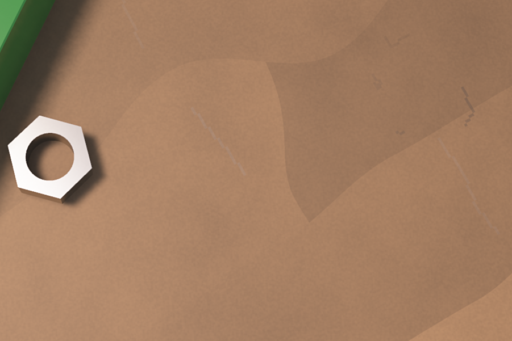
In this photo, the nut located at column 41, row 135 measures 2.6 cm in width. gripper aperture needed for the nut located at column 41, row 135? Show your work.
Actual span = 2.6 cm (from the question)
No estimate is needed, so the answer is 2.6 cm.
